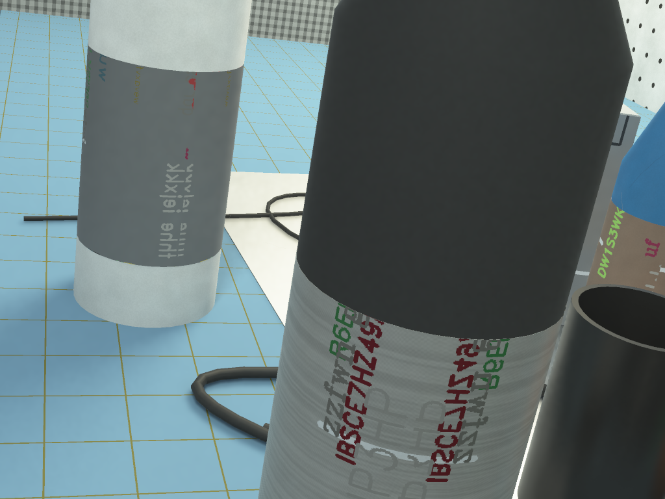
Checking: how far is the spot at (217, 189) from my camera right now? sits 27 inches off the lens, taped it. 27 inches
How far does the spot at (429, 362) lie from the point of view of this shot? approximately 13.2 inches
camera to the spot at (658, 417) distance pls approximately 19.8 inches
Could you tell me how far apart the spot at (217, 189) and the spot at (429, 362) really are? approximately 14.9 inches
